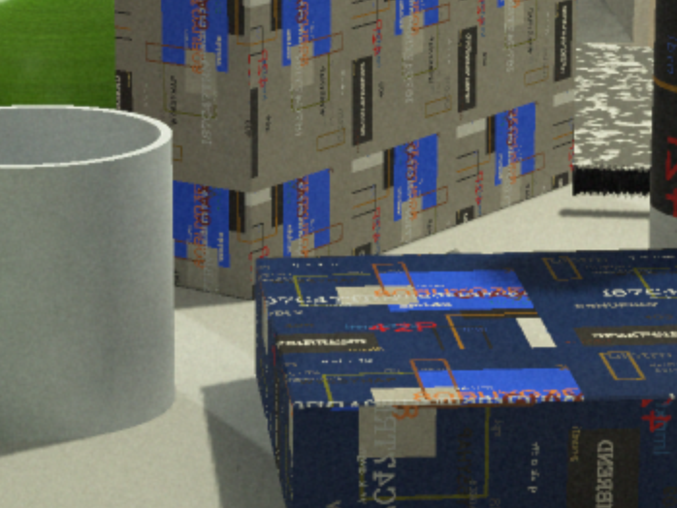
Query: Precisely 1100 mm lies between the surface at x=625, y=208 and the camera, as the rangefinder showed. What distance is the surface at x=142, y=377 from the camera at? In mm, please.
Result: 860 millimeters
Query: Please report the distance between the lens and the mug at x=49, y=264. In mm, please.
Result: 836 millimeters
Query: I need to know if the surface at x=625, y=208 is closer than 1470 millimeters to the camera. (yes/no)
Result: Yes
